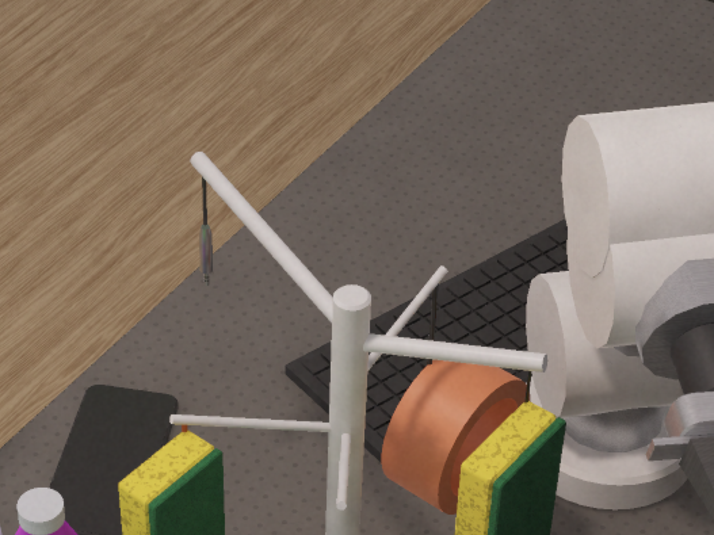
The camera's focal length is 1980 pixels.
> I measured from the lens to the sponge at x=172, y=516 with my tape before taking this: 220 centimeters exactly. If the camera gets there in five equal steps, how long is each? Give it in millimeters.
It works out to 440 mm.
